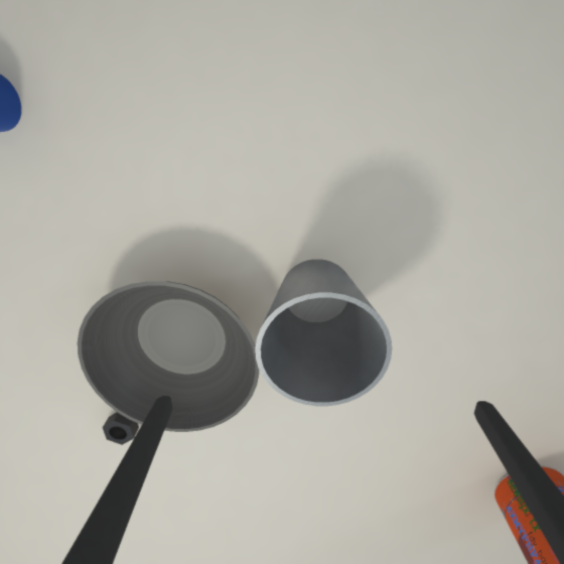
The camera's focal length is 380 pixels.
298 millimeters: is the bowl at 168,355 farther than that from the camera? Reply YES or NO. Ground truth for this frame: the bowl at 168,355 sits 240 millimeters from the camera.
NO
